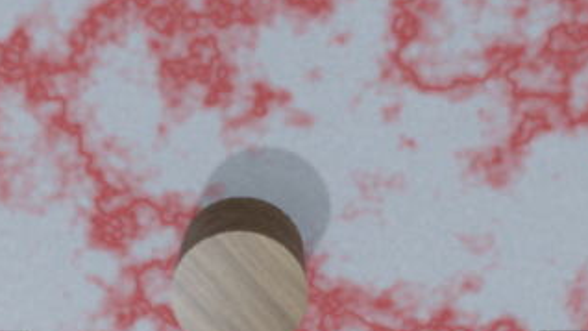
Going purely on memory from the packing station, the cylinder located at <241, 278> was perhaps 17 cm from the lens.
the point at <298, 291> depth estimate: 22.4 cm
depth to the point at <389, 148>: 24 cm
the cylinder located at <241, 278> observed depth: 22.2 cm
